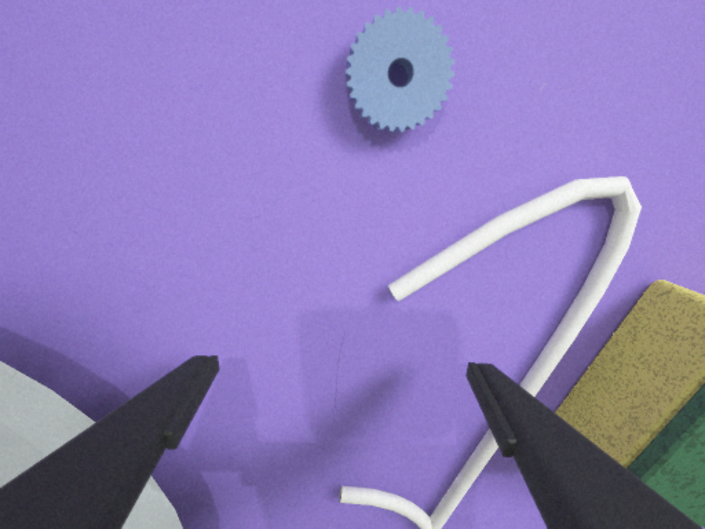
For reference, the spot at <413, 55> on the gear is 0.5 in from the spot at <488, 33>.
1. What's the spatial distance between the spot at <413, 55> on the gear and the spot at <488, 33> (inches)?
0.5 in.
